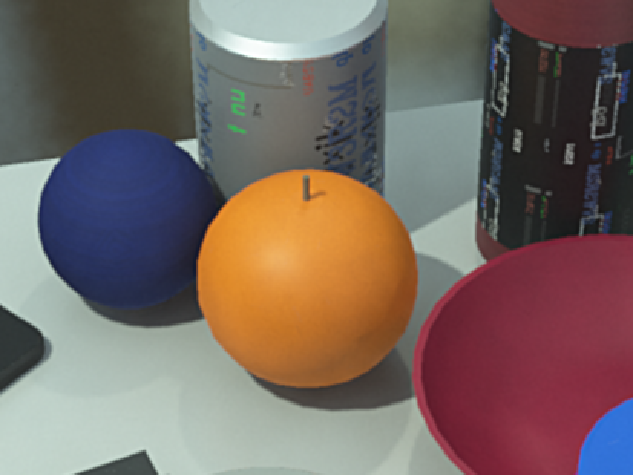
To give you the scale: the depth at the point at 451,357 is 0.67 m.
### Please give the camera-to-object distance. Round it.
It's 0.67 m, as stated.

